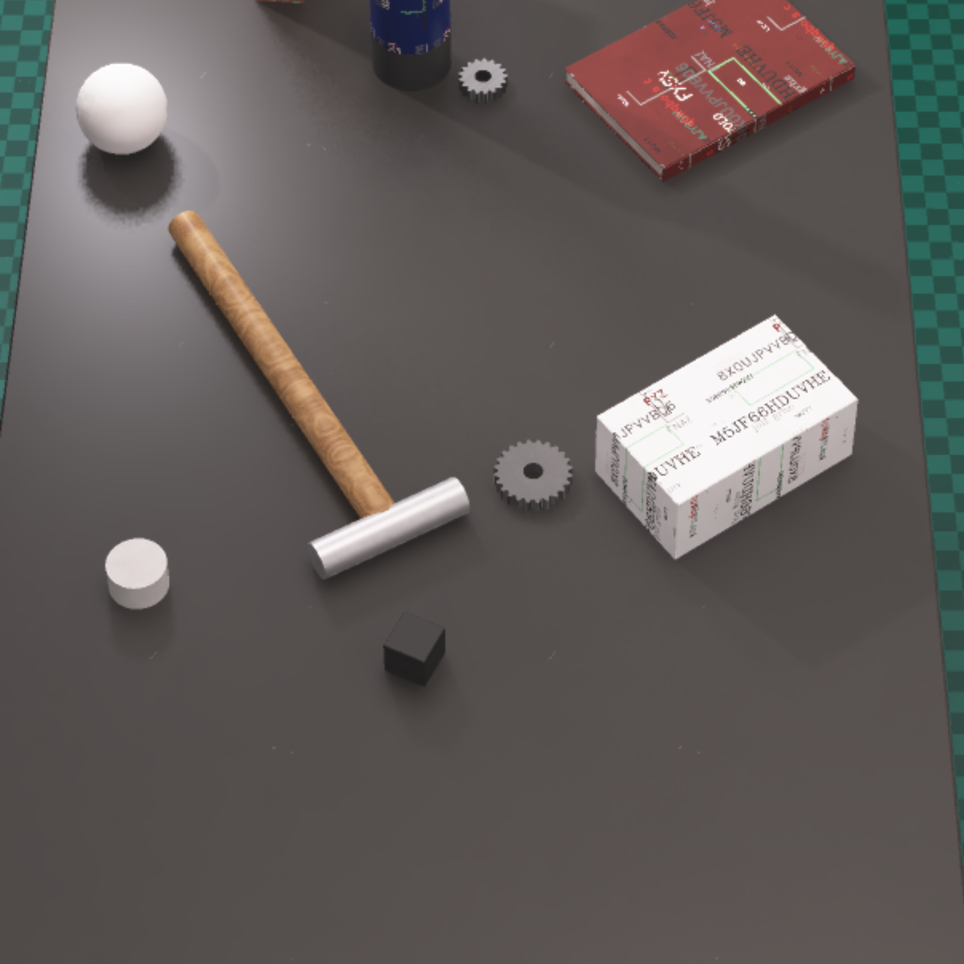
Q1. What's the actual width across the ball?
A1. ~0.06 meters

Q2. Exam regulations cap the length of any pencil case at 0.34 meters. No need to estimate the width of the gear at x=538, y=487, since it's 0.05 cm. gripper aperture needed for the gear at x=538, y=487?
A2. I think there's been a mix-up: it looks like 0.05 meters, not 0.05 cm.

